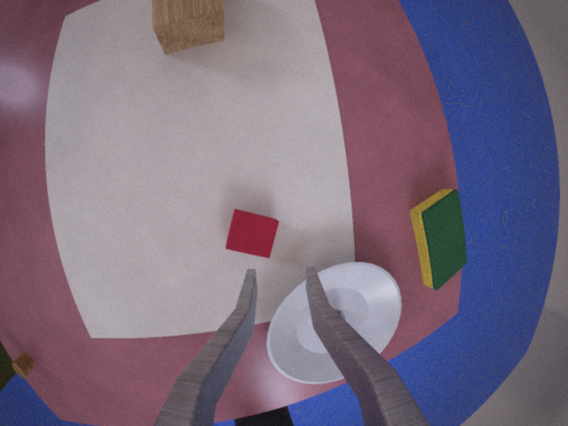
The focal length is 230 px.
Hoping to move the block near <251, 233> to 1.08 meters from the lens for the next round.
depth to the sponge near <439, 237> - 0.21 meters.
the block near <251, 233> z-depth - 0.17 meters.
